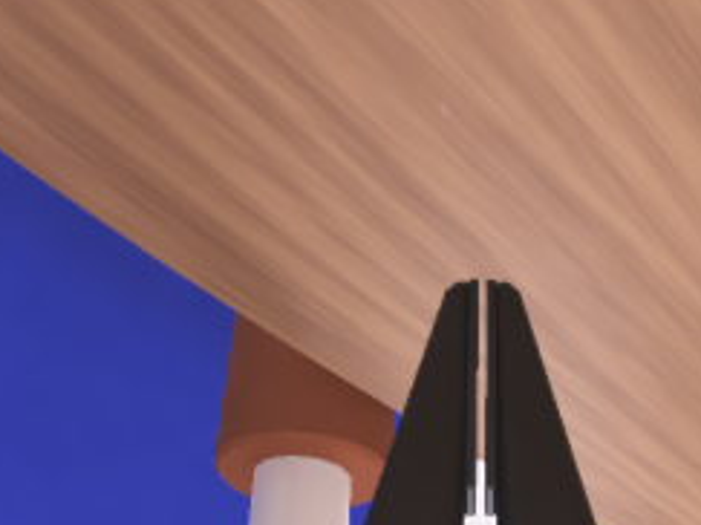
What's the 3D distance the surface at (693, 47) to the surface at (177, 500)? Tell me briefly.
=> Going straight from the surface at (693, 47) to the surface at (177, 500) covers 60.1 cm.
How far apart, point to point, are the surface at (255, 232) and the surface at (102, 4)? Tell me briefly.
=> Taking depth into account, the surface at (255, 232) and the surface at (102, 4) are 11 cm apart.
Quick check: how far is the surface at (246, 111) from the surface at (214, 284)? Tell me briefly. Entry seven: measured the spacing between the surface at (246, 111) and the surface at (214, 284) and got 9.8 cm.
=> Taking depth into account, the surface at (246, 111) and the surface at (214, 284) are 9.8 cm apart.
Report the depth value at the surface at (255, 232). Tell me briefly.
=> Seen from the camera, the surface at (255, 232) lies at a depth of 35.4 cm.
